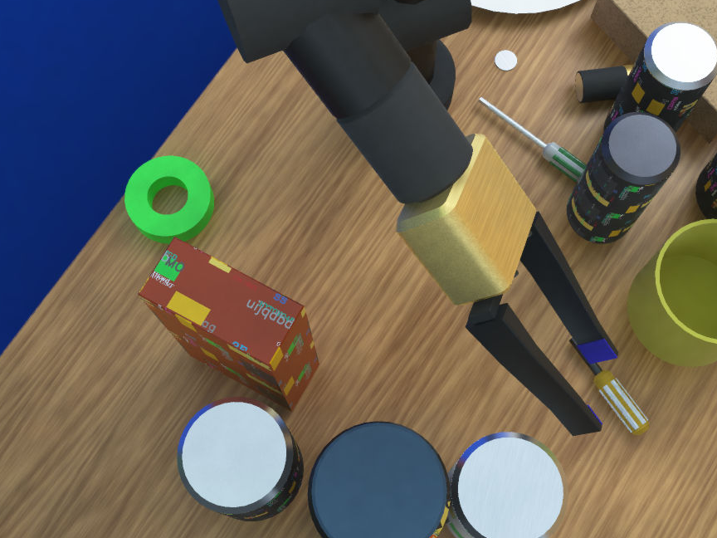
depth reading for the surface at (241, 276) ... 60 cm
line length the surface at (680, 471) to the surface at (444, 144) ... 36 cm
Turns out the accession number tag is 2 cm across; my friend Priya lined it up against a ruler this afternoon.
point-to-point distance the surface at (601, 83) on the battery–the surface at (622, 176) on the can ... 16 cm
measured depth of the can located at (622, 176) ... 66 cm
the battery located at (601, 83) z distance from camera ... 80 cm
